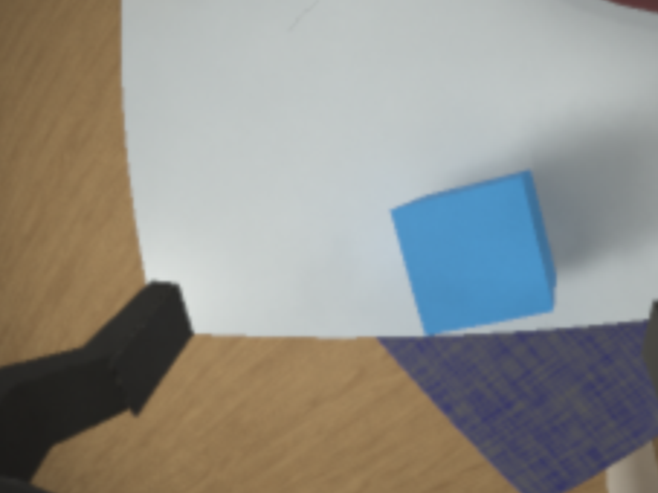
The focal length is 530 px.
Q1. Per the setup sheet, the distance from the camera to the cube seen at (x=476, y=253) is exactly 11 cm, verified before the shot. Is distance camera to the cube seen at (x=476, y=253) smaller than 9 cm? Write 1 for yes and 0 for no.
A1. 0

